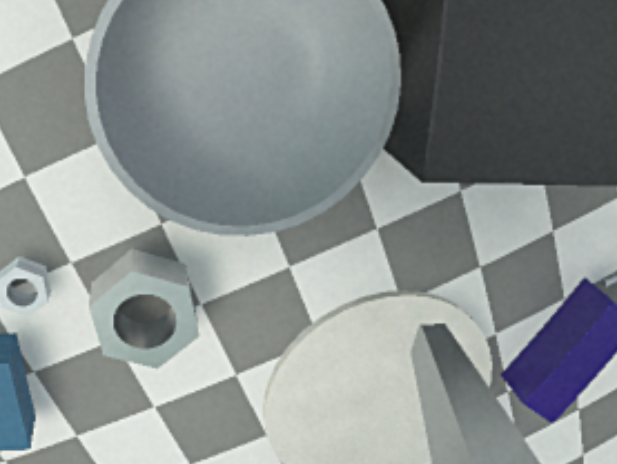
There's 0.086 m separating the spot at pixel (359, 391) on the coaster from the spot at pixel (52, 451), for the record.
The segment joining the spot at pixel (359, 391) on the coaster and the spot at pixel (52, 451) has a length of 0.086 m.
